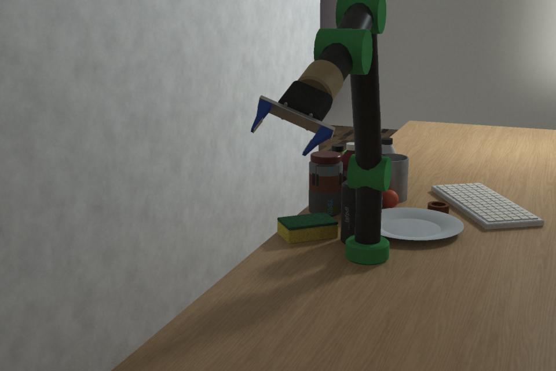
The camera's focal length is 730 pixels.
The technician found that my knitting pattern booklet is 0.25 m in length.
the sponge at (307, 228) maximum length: 0.12 m
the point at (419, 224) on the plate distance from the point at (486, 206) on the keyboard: 0.18 m
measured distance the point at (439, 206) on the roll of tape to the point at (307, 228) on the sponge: 0.34 m
